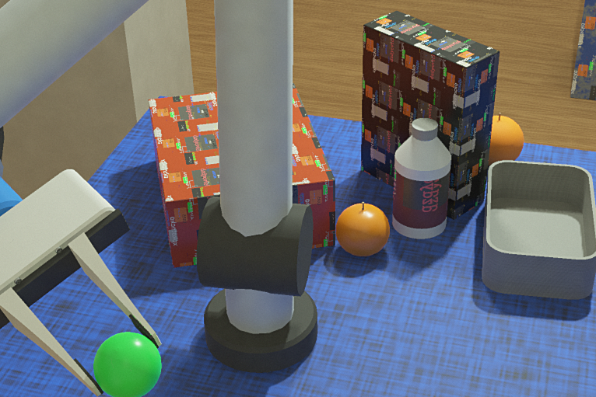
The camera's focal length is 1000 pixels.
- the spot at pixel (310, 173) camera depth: 116.7 centimeters.
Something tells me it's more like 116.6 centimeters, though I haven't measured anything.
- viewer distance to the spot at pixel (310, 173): 116.7 centimeters.
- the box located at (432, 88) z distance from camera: 118.3 centimeters.
